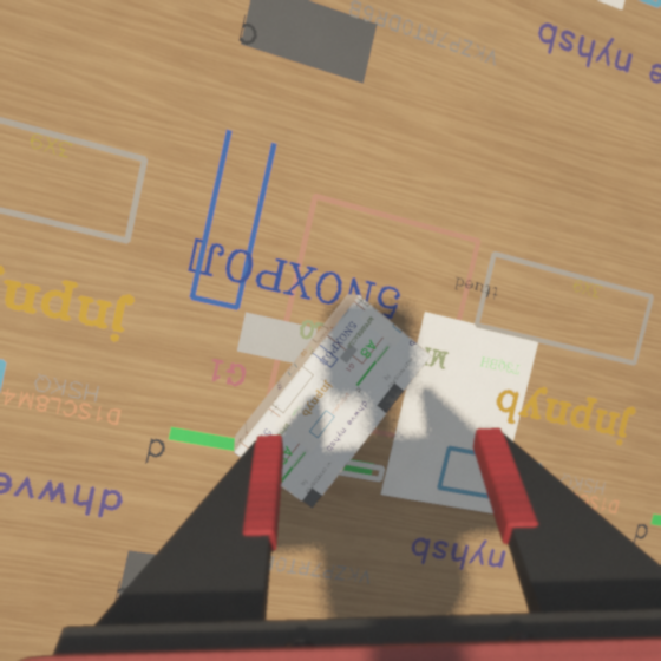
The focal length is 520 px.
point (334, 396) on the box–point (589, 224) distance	178 millimeters
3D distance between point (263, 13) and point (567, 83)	167 millimeters
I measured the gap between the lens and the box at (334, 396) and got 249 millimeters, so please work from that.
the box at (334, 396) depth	249 millimeters
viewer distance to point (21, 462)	255 millimeters
